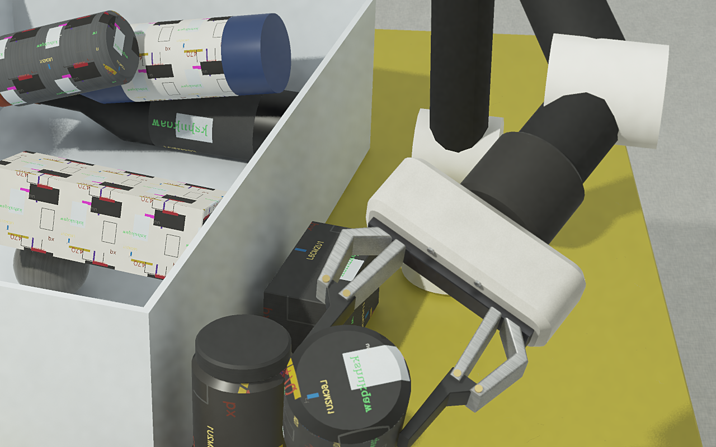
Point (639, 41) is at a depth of 3578 mm.
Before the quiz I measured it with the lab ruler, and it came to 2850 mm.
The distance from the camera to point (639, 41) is 2850 mm.
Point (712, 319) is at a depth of 2089 mm.
